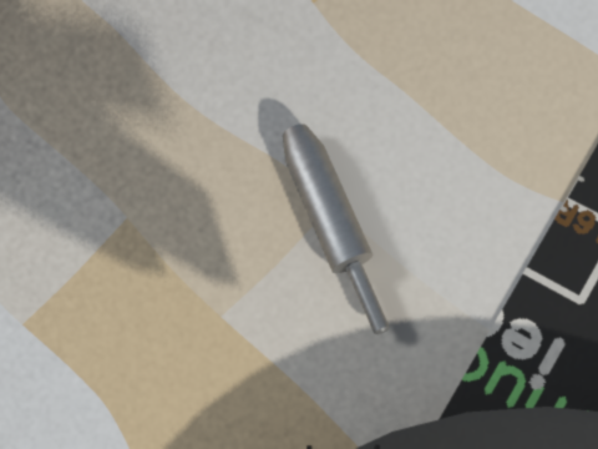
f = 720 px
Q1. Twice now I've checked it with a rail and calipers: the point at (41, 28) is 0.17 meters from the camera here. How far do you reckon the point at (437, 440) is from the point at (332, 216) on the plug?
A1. 0.044 meters

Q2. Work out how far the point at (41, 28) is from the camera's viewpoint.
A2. It's 0.17 meters.

